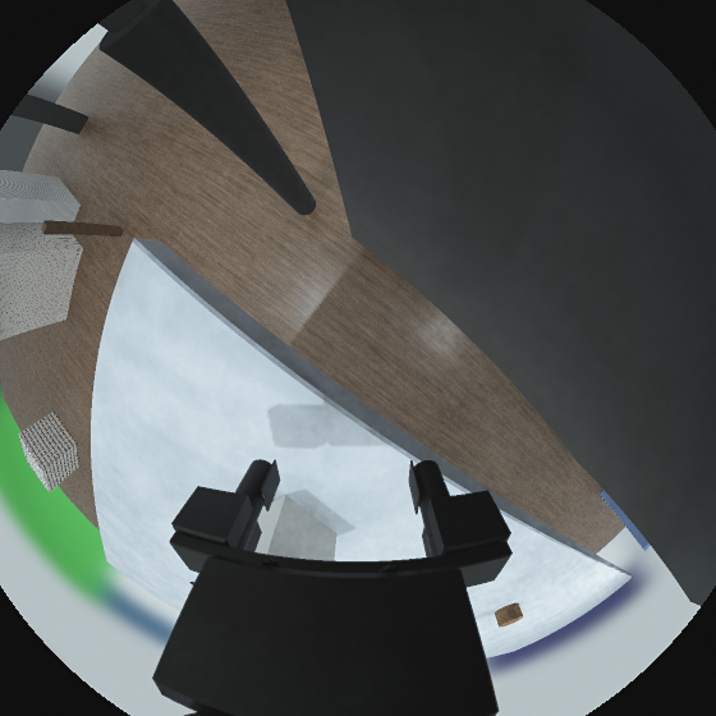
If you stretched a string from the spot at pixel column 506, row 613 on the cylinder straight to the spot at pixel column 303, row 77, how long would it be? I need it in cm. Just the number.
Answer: 186.5
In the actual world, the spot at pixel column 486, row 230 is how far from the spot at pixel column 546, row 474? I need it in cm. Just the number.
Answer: 181.5
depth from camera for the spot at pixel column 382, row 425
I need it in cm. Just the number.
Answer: 15.4
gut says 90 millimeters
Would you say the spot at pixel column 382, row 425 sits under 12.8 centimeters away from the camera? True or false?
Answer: False.
